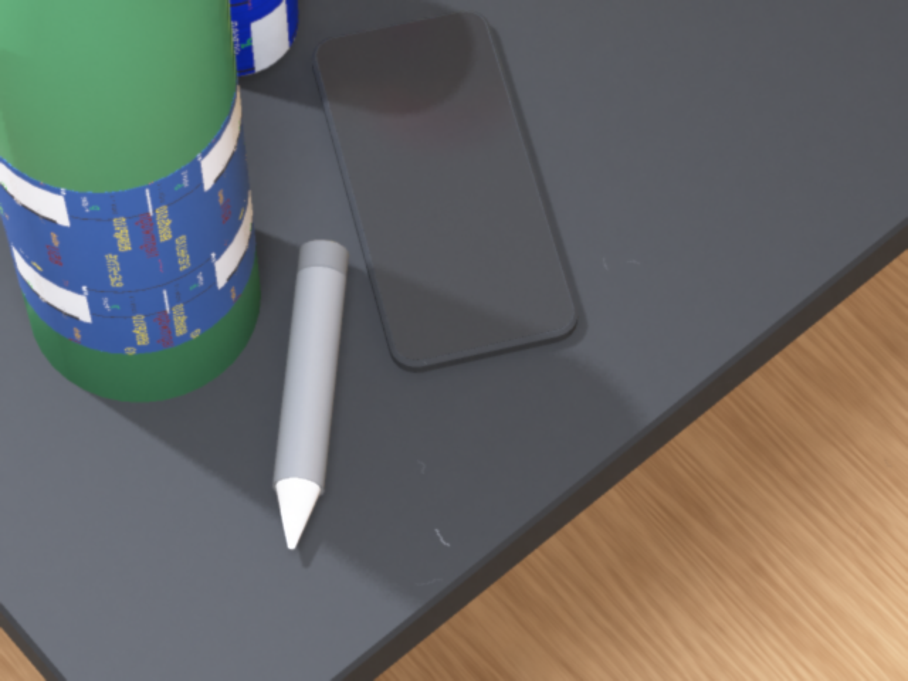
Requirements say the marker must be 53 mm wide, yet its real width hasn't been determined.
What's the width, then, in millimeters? 18 mm
